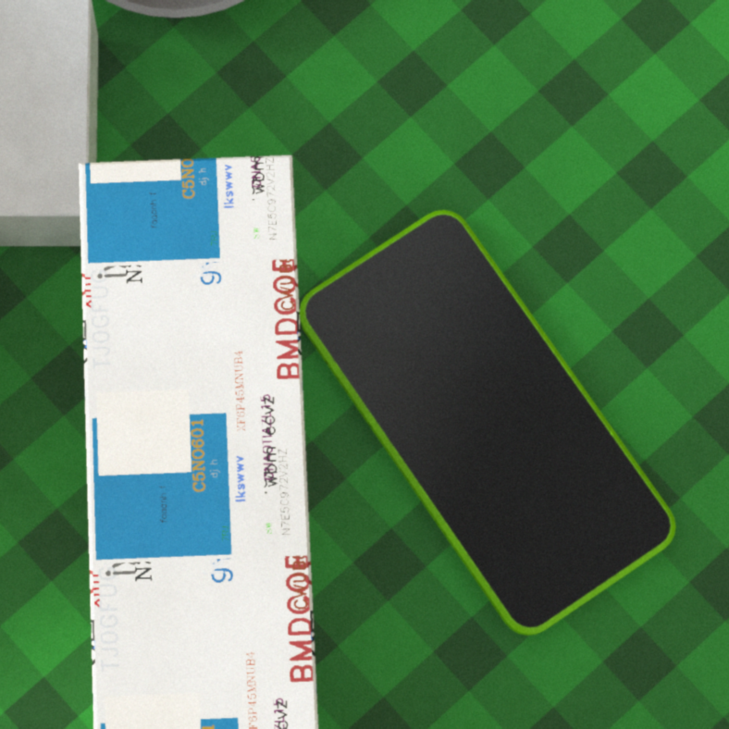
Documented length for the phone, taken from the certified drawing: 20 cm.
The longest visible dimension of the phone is 20 cm.
